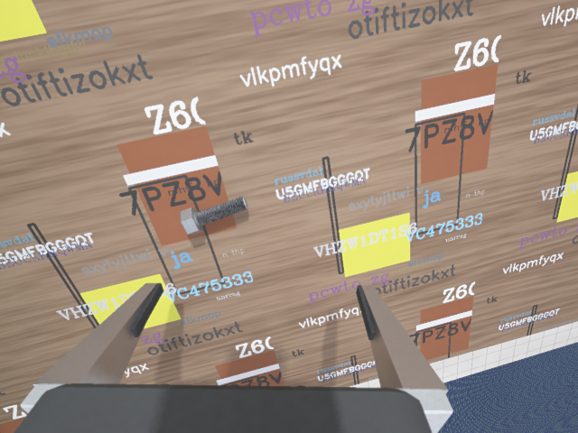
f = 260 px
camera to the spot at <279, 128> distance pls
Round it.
13 cm

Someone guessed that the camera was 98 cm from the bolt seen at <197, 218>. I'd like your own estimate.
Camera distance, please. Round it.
13 cm

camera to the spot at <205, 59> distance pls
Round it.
11 cm

